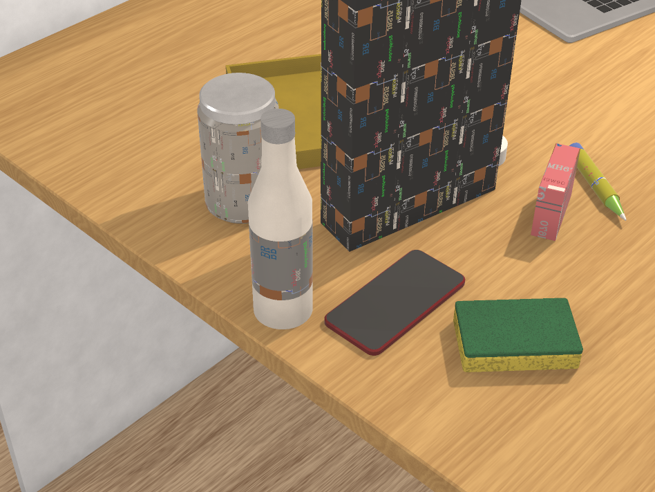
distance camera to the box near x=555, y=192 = 1136 millimeters
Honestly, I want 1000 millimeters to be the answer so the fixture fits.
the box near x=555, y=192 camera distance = 1136 millimeters
